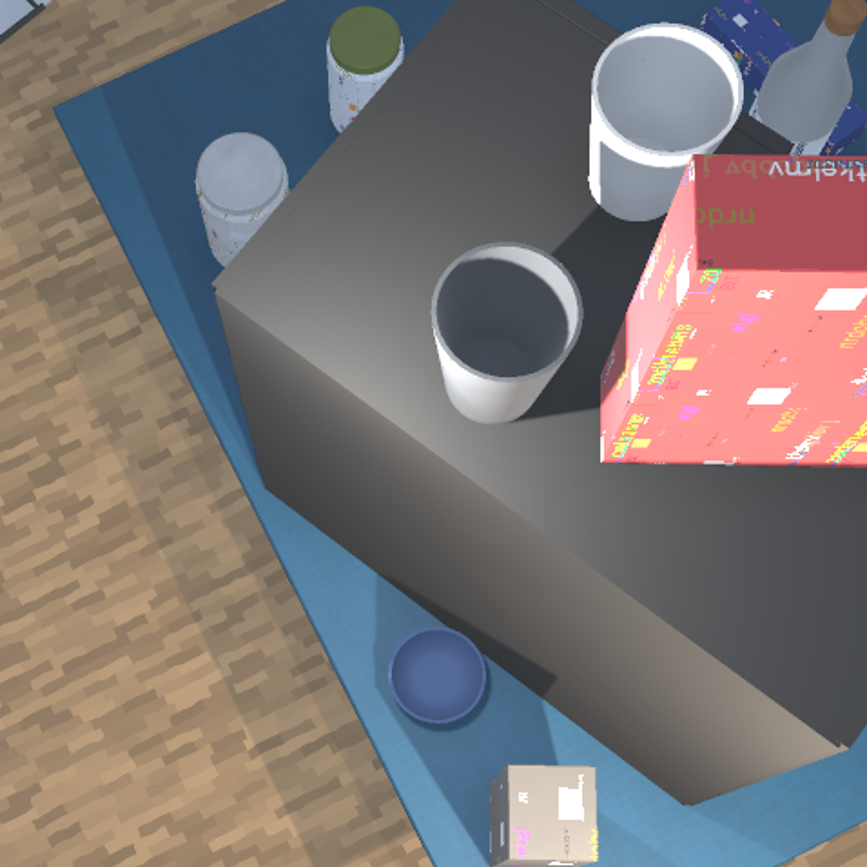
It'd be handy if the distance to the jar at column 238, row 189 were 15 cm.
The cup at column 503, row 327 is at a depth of 96.2 cm.
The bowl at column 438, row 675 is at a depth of 139.4 cm.
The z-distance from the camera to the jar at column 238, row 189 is 137.9 cm.
